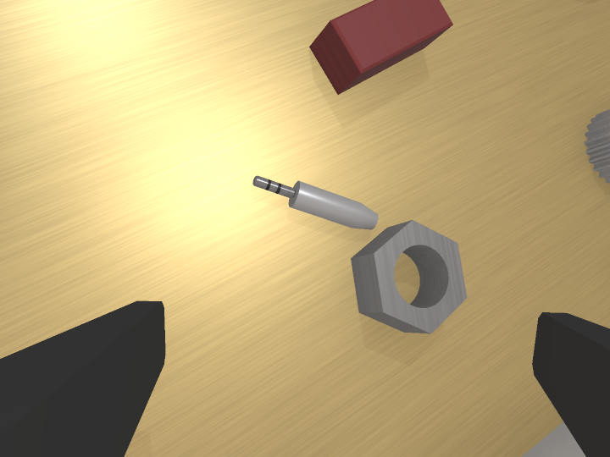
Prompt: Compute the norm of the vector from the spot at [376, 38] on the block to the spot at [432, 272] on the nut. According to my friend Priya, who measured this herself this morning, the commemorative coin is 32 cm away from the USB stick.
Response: approximately 8 cm

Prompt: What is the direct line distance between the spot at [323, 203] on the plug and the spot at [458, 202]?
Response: approximately 6 cm

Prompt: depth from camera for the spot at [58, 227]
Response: approximately 15 cm

